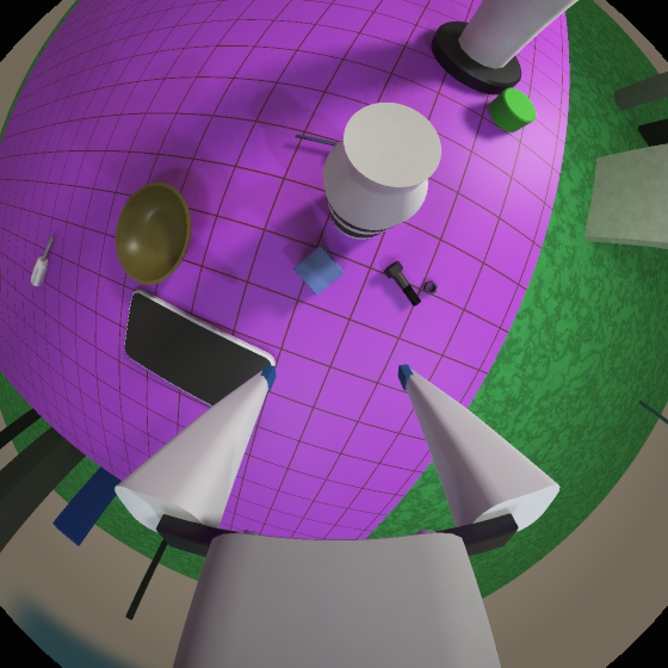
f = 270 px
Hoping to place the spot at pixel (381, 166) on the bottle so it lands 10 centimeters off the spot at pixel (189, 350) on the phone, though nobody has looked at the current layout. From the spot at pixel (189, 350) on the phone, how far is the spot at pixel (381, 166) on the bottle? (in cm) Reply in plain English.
Straight-line distance, the spot at pixel (189, 350) on the phone to the spot at pixel (381, 166) on the bottle: 21.5 centimeters.

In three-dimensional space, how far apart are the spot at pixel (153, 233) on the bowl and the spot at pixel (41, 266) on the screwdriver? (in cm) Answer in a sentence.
The Euclidean distance from the spot at pixel (153, 233) on the bowl to the spot at pixel (41, 266) on the screwdriver measures 20.7 centimeters.

